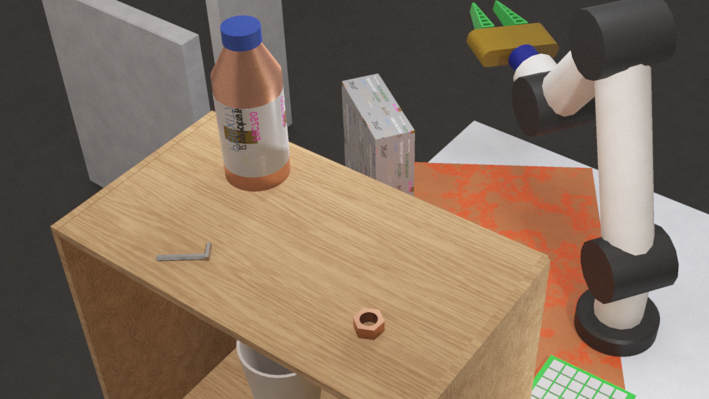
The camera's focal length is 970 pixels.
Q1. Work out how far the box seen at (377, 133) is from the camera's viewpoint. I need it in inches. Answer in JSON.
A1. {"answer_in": 58.5}

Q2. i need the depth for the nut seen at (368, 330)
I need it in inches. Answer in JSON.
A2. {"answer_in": 26}

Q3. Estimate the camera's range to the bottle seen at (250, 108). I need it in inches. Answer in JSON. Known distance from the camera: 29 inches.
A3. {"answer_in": 29}

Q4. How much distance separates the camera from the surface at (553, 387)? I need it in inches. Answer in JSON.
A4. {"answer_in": 53.4}

